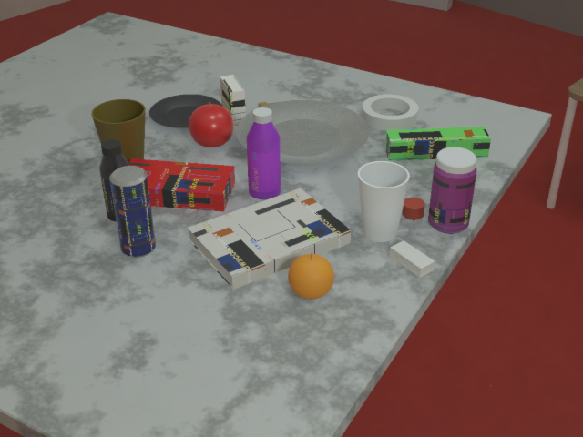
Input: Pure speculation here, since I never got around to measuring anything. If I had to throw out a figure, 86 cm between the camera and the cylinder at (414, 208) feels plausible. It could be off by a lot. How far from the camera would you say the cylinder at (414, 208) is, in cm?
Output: Maybe 128.2 cm.
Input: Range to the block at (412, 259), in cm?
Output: Around 118 cm.
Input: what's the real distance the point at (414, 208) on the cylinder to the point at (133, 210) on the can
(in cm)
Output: Roughly 43.7 cm.
